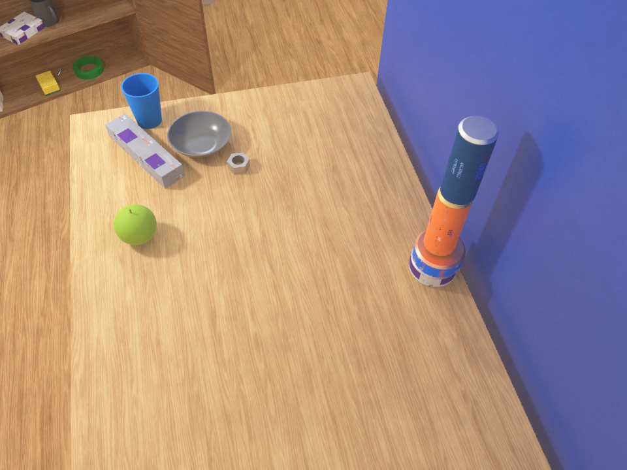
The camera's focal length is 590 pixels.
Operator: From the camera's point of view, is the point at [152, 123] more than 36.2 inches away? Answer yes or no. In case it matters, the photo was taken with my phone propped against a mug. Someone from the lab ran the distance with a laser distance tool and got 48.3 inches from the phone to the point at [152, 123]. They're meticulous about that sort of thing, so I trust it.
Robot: Yes
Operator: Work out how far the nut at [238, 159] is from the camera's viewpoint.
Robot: Approx. 46.5 inches
